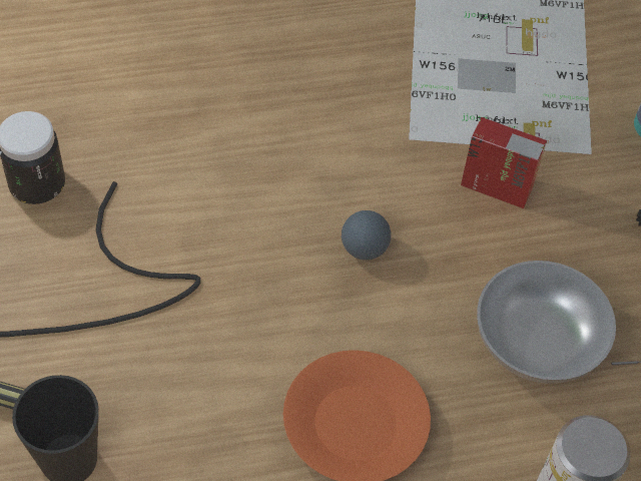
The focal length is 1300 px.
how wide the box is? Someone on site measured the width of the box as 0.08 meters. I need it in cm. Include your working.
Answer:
Physical size ≈ 8.0 cm, as given
There's nothing to calculate: the width is 8.0 cm.
